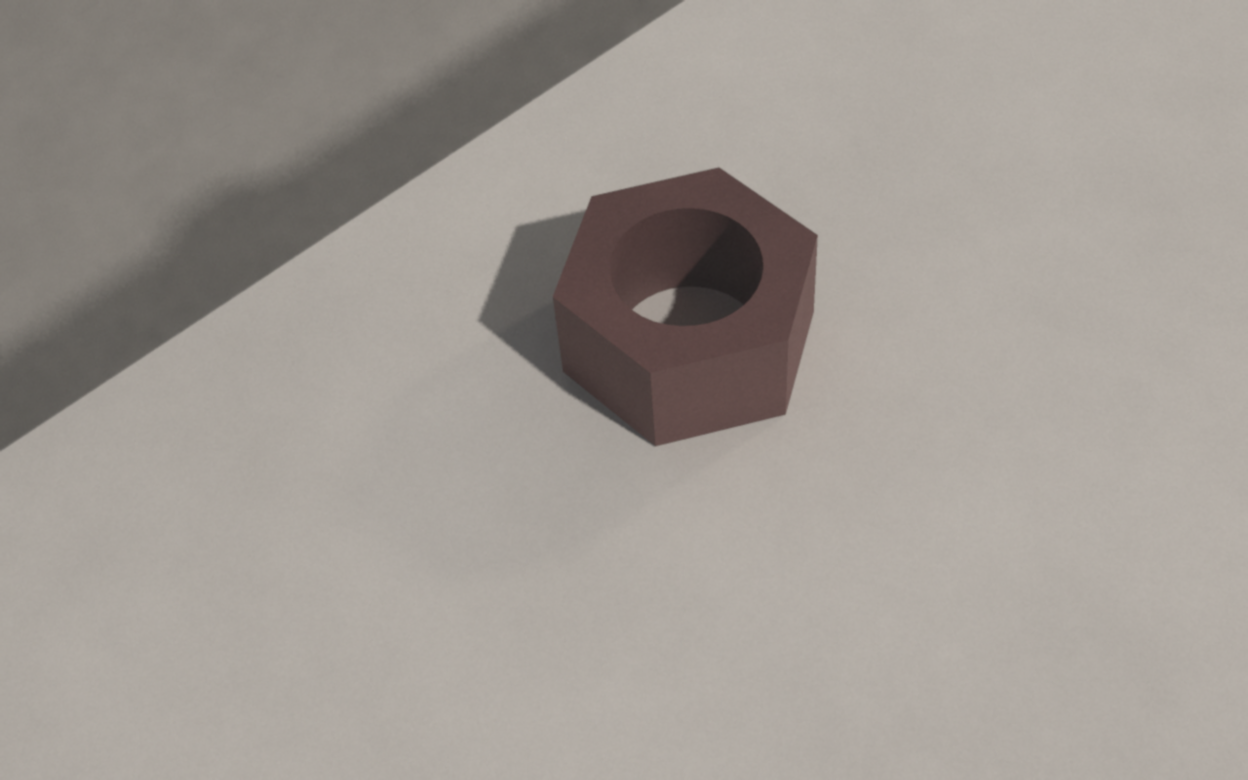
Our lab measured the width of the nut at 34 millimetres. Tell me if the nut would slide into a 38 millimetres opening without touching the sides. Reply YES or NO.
YES
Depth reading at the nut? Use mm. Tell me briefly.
Relative to the camera, the nut sits at a depth of 239 millimetres.
